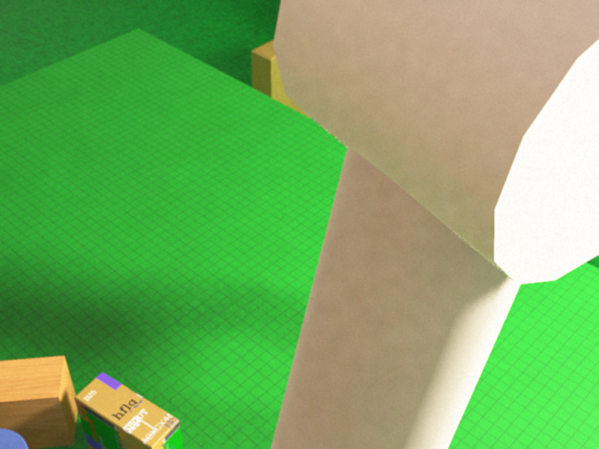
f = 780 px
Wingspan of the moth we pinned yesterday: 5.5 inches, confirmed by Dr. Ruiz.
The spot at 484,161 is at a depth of 8 inches.
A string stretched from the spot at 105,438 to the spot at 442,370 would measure 15.4 inches.
